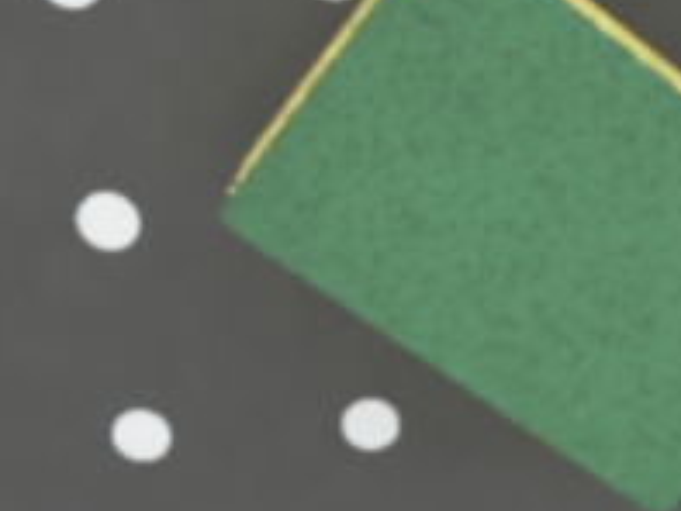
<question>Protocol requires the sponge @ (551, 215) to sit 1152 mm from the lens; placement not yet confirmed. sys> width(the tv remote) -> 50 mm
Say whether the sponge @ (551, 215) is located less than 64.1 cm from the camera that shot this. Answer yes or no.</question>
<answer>Yes</answer>
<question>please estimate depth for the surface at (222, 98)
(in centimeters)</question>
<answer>~25.8 cm</answer>
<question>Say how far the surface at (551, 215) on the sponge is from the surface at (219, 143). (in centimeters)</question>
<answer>~6.9 cm</answer>
